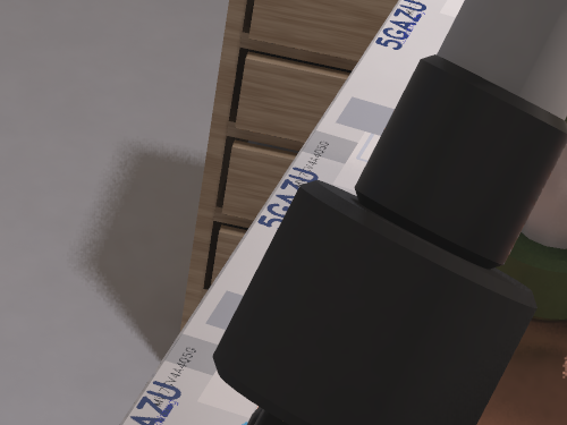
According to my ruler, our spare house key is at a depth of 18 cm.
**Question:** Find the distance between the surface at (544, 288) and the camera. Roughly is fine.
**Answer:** 131 cm or so.

